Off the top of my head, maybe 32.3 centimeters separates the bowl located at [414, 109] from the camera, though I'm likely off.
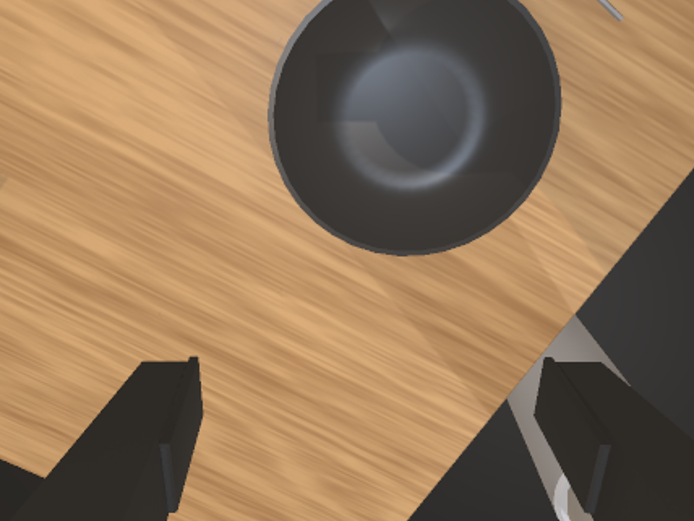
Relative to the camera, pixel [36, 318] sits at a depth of 35.7 centimeters.
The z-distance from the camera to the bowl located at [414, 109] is 30.2 centimeters.
